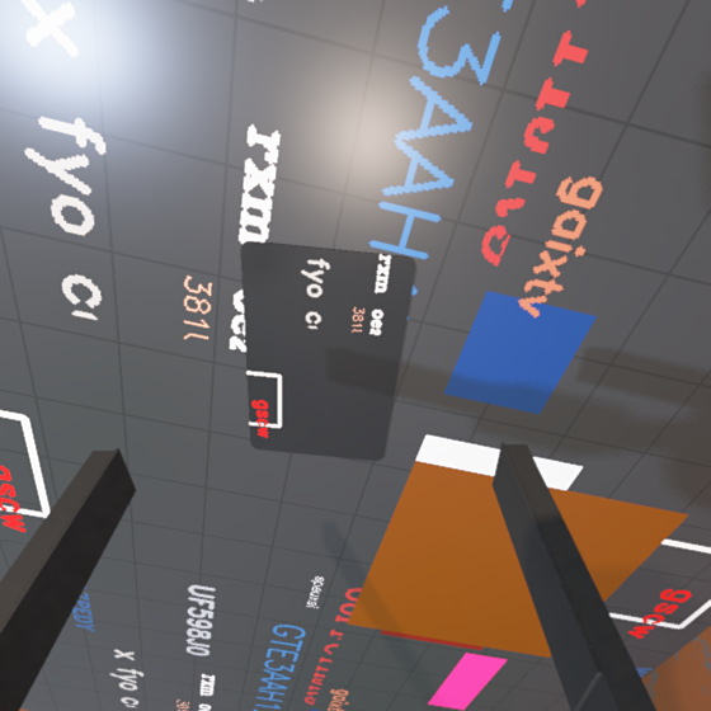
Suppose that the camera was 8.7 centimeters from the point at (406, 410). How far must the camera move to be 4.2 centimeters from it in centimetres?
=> 4.5
